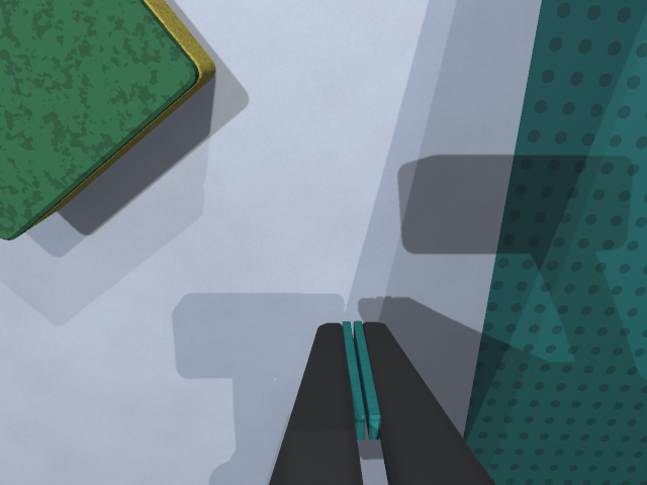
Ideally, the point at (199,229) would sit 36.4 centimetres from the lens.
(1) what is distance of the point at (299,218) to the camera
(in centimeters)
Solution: 15.2 centimetres
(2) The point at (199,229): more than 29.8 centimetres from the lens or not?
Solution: No
